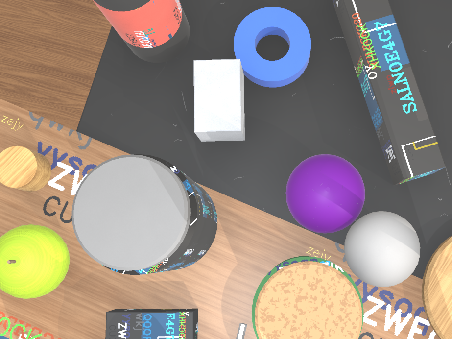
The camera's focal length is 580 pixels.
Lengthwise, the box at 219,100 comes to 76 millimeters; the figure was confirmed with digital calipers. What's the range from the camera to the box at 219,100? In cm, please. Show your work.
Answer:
Physical size = 7.6 cm (as stated)
Opposite edges: (218, 59), (219, 140)
Size in the image = sqrt((219 - 218)^2 + (140 - 59)^2) = 81 px
Distance from the camera = focal length * physical size / size in the image = 580 * 7.6 / 81 = 54.4 cm
